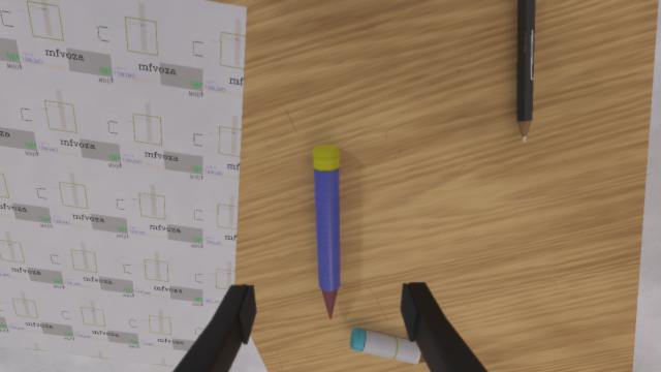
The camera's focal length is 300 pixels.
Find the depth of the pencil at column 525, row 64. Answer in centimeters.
17.6 cm

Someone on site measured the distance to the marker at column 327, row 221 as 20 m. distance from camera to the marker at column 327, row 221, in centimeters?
That 20 m doesn't fit this picture. I'd estimate 20.4 cm.

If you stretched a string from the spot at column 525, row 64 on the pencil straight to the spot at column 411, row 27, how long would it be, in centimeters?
6.9 cm

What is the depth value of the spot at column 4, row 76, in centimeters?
19.1 cm

